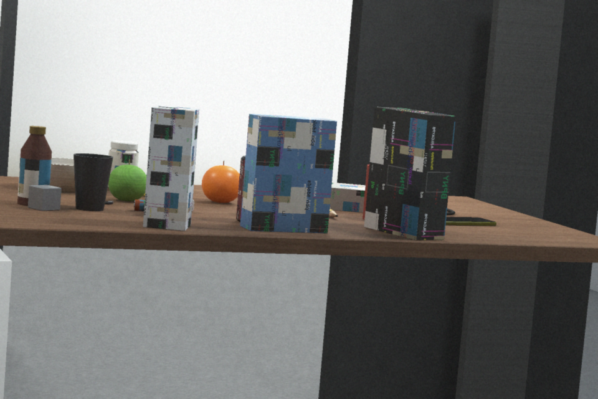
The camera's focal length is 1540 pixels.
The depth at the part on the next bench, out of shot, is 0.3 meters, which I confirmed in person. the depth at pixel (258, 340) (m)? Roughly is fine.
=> approximately 5.6 meters
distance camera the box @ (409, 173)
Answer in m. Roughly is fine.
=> approximately 2.8 meters
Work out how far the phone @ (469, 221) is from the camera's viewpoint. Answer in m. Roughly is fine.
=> approximately 3.1 meters
